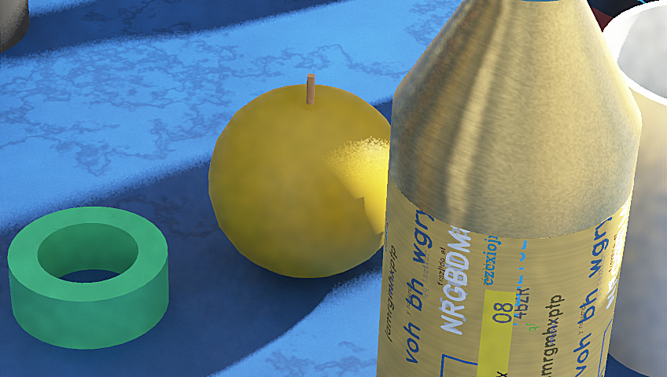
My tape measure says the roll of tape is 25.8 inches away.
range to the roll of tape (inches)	25.8
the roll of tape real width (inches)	2.3
